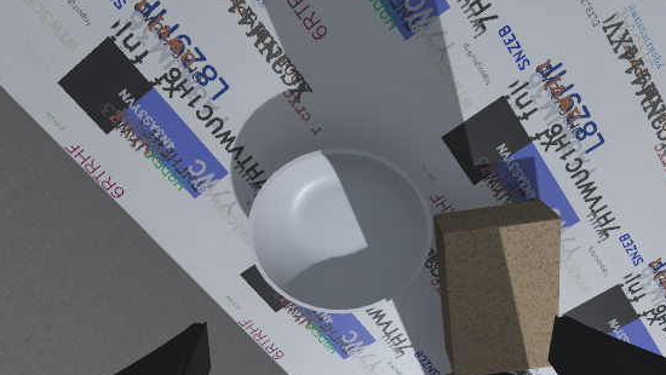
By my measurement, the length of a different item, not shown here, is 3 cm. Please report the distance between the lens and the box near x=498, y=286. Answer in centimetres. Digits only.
28
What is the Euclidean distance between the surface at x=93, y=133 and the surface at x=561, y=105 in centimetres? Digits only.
30
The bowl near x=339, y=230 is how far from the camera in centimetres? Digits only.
29
